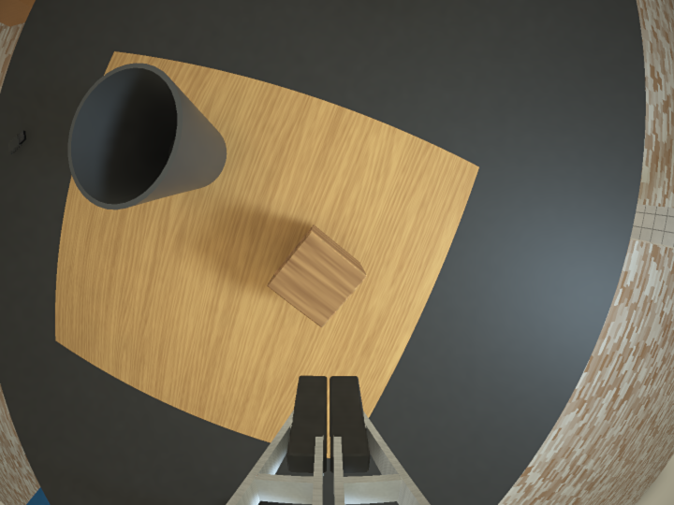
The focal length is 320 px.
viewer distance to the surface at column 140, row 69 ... 13cm.
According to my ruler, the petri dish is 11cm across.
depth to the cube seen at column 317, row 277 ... 21.7cm.
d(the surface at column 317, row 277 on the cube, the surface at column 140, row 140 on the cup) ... 17cm.
